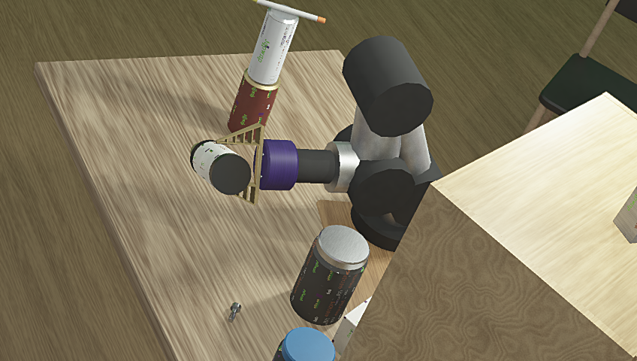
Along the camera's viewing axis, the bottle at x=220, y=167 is 144 cm out.
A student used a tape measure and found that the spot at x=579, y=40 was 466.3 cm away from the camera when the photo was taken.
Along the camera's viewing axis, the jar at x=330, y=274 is 146.8 cm out.
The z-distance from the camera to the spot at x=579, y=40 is 466.3 cm.
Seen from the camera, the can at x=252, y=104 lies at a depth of 176.3 cm.
